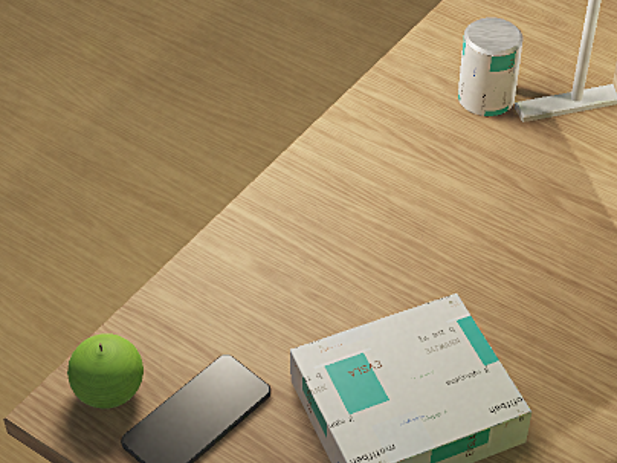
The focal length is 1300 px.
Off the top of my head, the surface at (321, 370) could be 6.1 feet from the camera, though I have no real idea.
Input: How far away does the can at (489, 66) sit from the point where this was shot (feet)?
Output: 5.3
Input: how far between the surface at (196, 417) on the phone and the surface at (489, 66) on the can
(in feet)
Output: 1.9
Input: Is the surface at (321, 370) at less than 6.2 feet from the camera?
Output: Yes.
